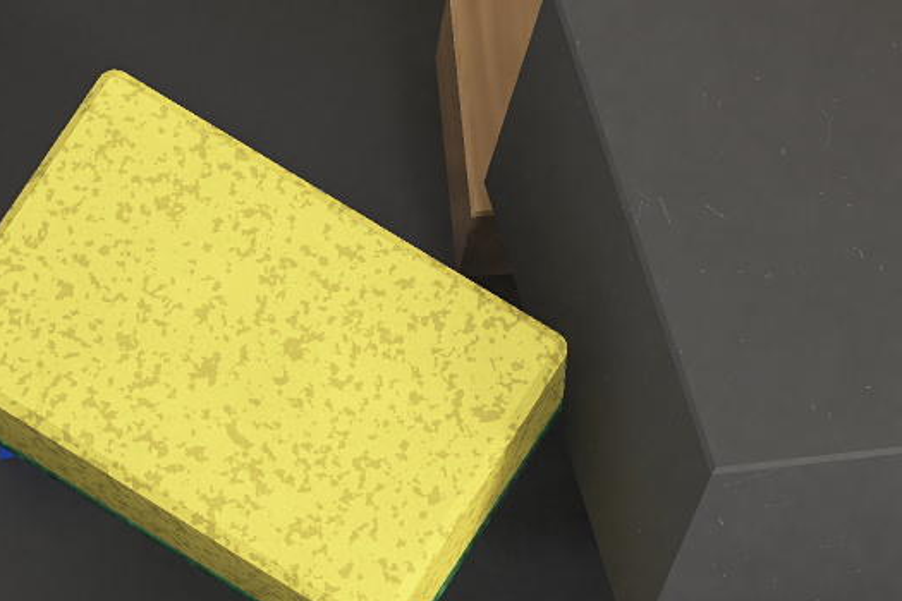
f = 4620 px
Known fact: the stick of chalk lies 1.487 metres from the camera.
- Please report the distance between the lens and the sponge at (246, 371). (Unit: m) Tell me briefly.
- The sponge at (246, 371) is at a depth of 0.768 metres.
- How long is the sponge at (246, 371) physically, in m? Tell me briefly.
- The span of the sponge at (246, 371) along its longest direction is 0.097 metres.
